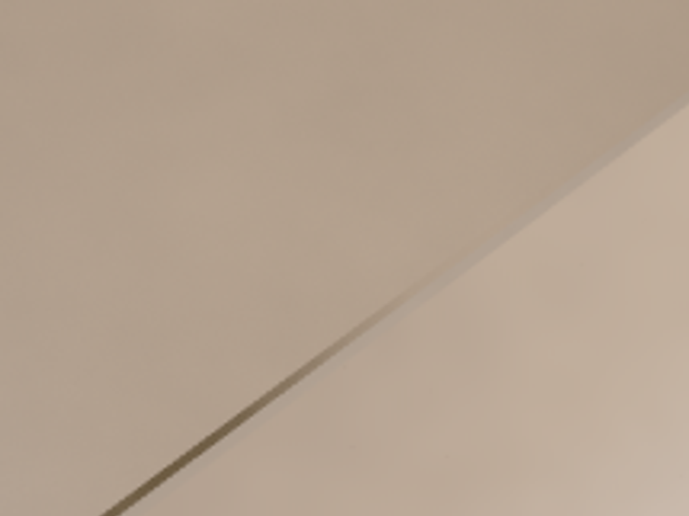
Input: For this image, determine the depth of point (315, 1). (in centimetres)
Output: 27.1
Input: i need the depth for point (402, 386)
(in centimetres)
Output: 104.8
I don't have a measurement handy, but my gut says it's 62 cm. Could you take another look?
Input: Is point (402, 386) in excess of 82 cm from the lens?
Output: yes
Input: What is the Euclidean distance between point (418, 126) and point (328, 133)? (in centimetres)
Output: 2.3
